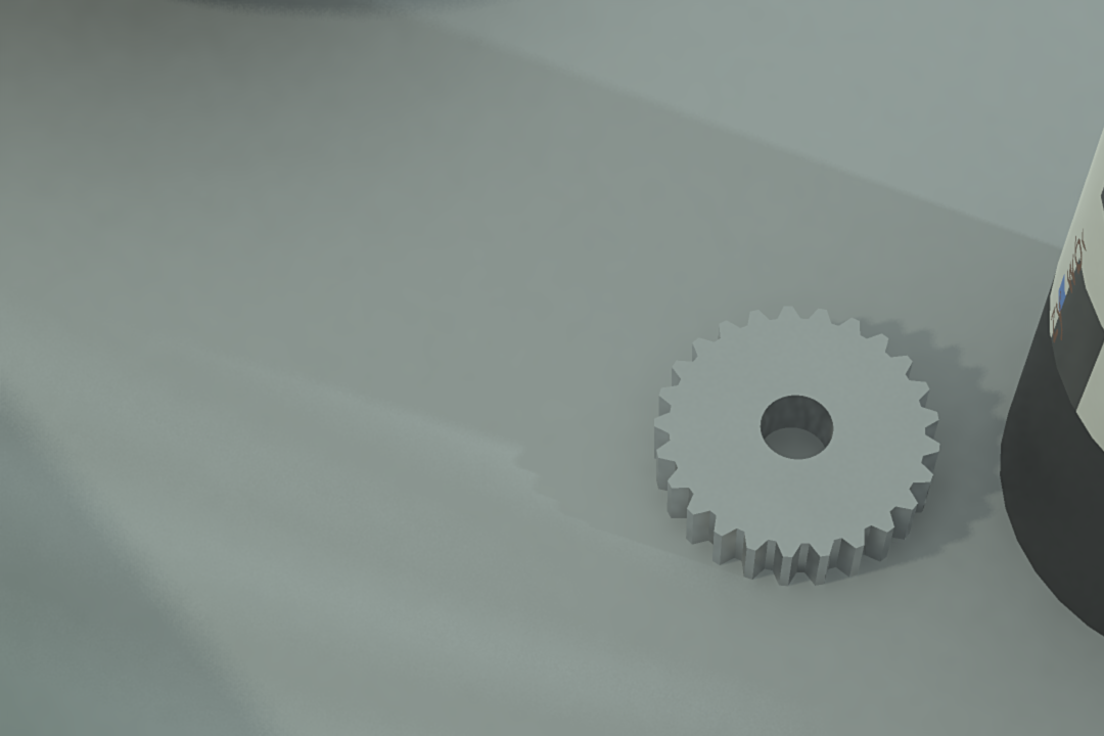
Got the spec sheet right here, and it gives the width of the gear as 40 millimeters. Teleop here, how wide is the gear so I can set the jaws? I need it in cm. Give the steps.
Actual span = 4.0 cm (your figure)
There's nothing to calculate: the width is 4.0 cm.
